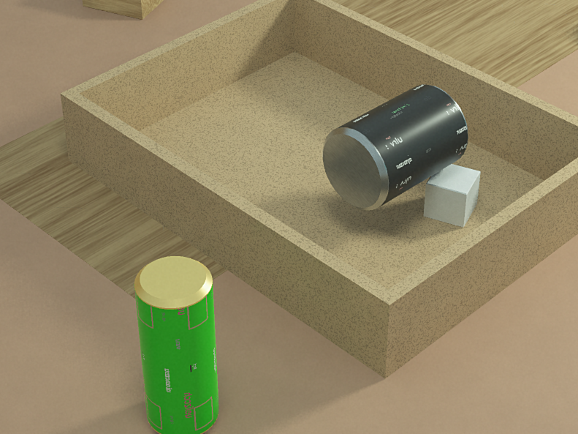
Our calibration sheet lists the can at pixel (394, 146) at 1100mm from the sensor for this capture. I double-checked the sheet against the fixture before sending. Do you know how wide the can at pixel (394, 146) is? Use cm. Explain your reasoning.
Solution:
Depth = 110.0 cm, as given
Edges: (375, 108), (416, 184)
Apparent size = sqrt((416 - 375)^2 + (184 - 108)^2) = 86 px
Focal length: about 1280 px
True size = depth * apparent size / focal length = 110.0 * 86 / 1280 = 7.4 cm
